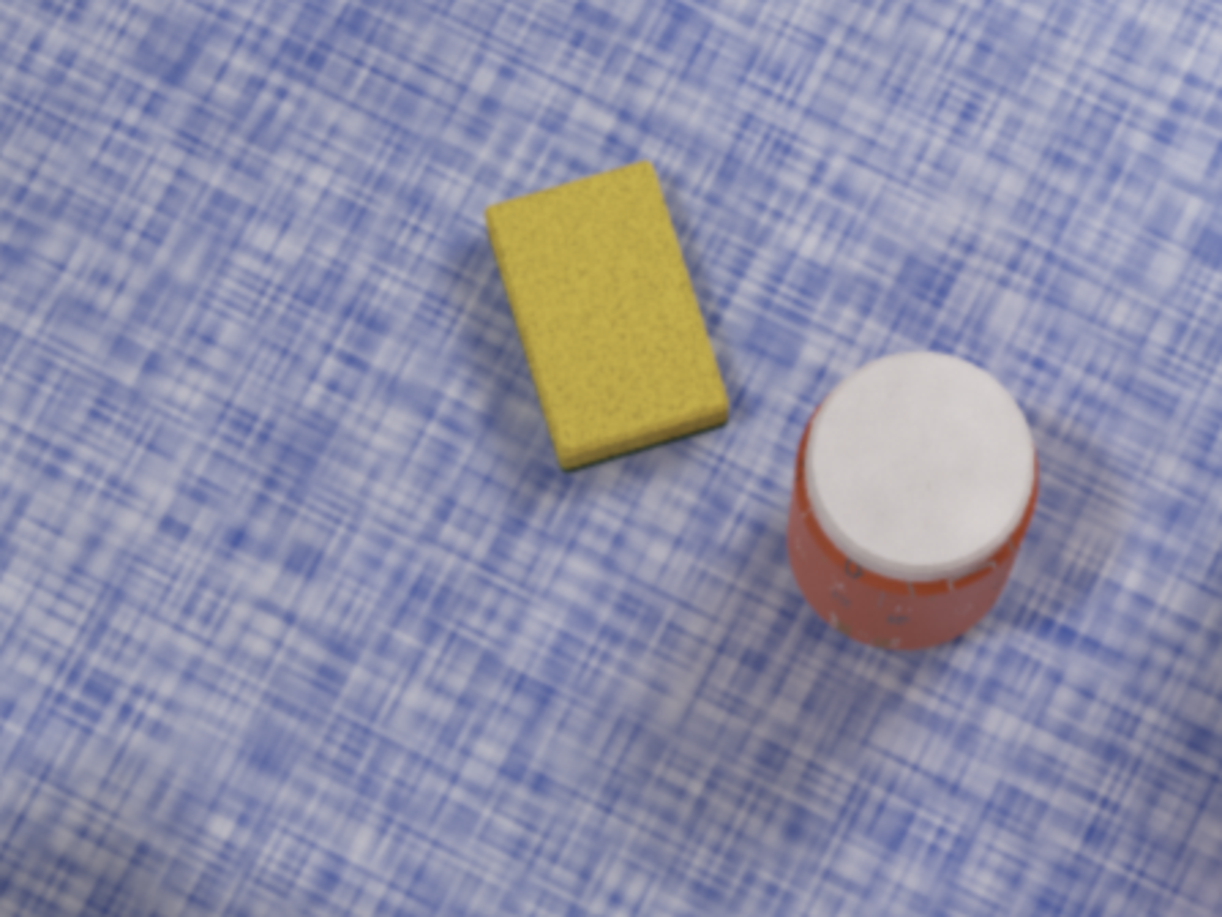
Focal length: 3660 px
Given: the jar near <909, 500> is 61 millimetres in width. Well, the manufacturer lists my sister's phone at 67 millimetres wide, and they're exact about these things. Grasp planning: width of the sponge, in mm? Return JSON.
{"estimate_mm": 49}
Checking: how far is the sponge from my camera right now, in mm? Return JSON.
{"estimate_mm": 1023}
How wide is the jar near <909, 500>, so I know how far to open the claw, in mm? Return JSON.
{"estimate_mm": 61}
